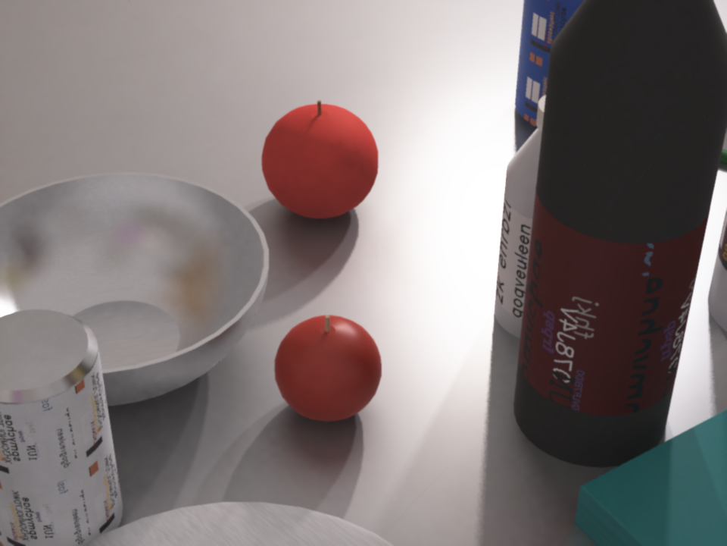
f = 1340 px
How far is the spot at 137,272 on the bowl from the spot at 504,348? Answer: 24 centimeters
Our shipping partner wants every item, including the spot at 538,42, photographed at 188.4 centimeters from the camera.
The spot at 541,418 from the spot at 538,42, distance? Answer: 34.1 centimeters
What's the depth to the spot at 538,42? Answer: 97.4 centimeters
